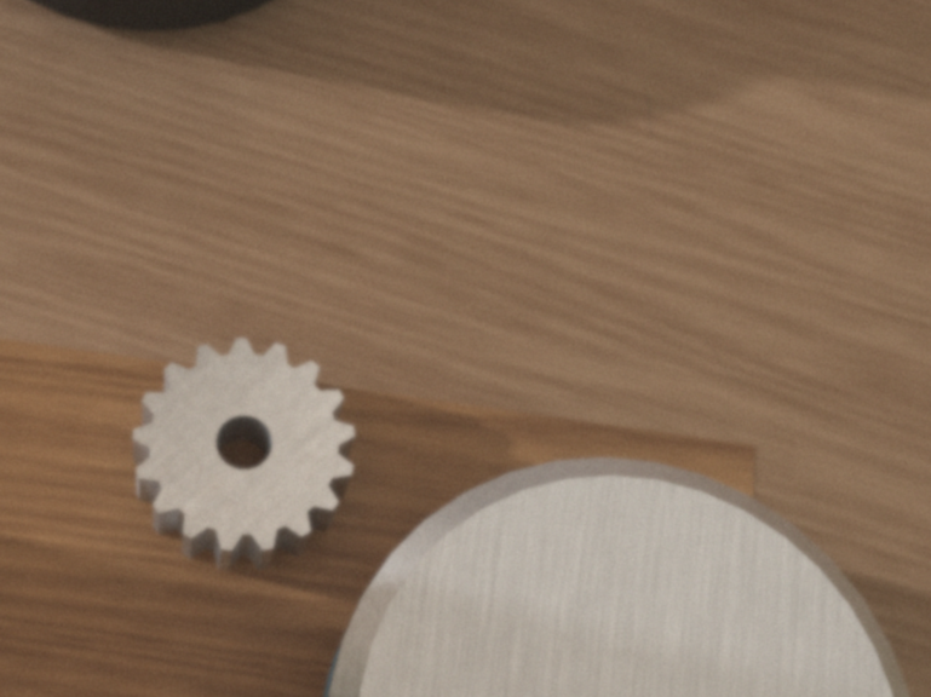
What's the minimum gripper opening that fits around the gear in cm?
~3.5 cm
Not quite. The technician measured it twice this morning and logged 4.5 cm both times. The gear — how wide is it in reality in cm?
4.5 cm
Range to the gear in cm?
~41.2 cm
